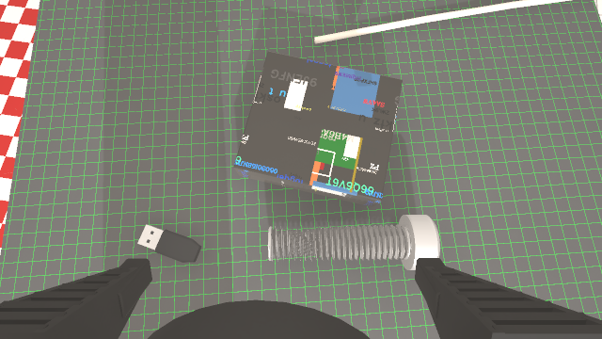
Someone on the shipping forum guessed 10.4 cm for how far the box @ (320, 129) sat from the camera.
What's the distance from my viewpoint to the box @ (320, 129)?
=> Approximately 19.8 cm.
